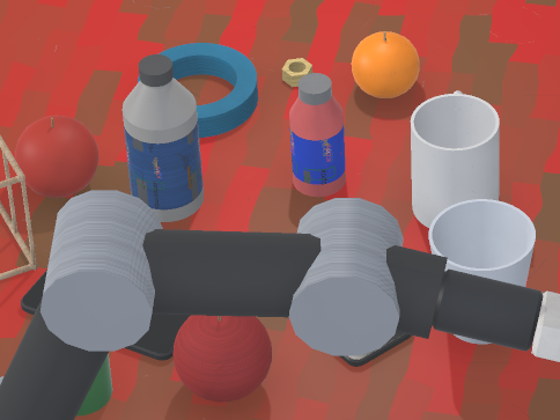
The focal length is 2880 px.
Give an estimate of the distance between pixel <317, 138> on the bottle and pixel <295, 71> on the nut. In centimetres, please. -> 20 cm.
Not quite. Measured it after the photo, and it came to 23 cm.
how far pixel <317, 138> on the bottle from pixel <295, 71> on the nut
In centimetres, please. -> 23 cm.
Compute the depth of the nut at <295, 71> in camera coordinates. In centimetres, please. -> 326 cm.
